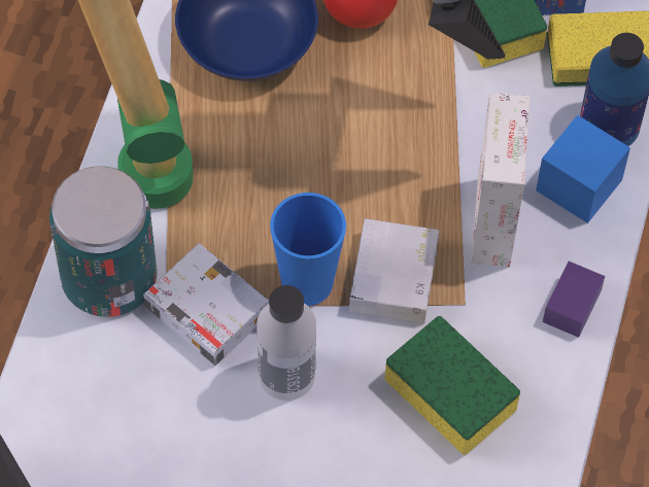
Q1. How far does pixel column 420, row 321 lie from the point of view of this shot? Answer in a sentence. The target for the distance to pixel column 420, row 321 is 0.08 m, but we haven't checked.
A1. The depth of pixel column 420, row 321 is 2.14 m.

